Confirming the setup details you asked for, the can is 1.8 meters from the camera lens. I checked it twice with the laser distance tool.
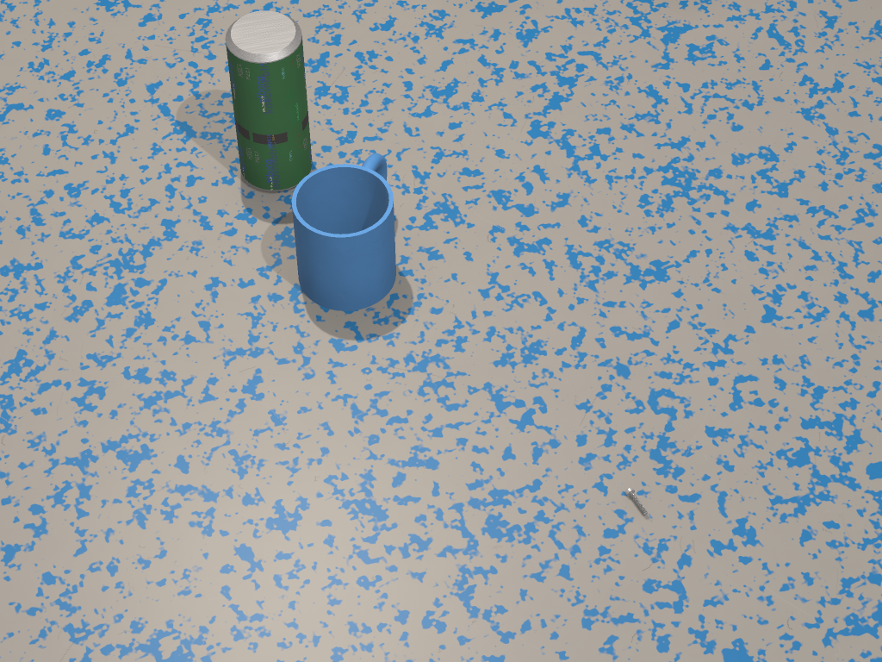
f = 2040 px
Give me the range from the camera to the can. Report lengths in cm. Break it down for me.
Depth ≈ 180.0 cm, as given
So the depth is 180.0 cm.
